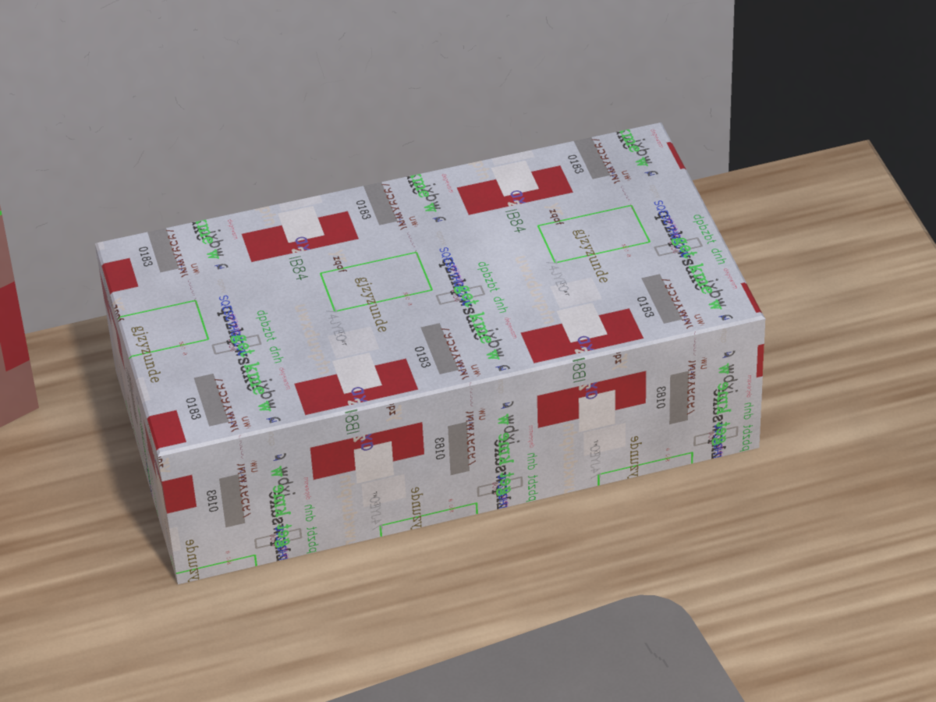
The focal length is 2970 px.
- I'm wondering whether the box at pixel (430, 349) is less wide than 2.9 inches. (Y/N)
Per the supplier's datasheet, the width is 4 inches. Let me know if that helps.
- N
